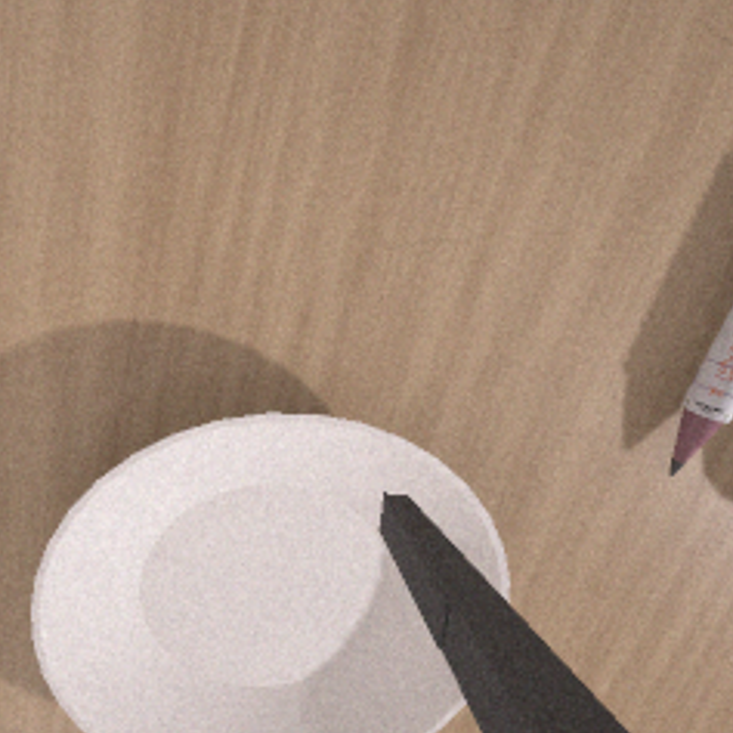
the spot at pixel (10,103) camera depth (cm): 17.8
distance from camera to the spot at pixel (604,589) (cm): 31
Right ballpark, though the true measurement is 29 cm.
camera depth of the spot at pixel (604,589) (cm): 29
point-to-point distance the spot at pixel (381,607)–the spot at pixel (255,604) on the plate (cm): 5
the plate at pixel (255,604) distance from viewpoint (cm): 24.6
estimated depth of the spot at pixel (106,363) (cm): 20
